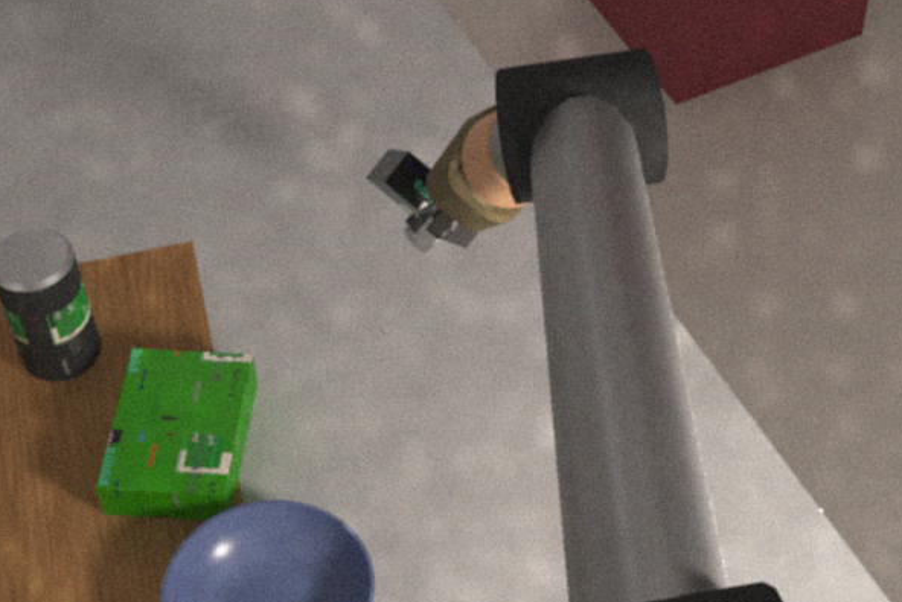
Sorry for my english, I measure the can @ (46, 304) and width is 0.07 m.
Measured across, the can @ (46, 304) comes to 0.07 m.
